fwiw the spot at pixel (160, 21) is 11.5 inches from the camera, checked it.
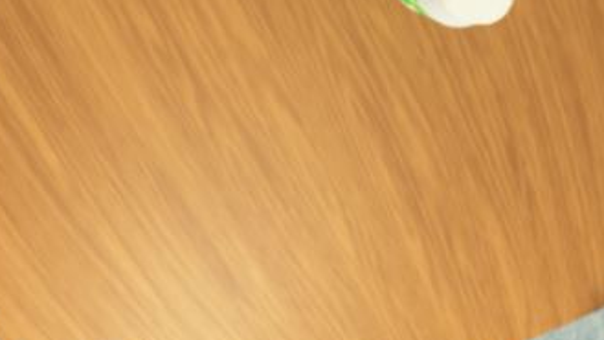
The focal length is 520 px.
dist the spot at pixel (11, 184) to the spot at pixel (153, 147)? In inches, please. 4.7 inches
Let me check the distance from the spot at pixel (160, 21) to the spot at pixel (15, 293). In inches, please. 10.1 inches
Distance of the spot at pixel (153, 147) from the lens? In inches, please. 12.7 inches
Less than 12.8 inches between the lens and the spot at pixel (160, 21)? Yes
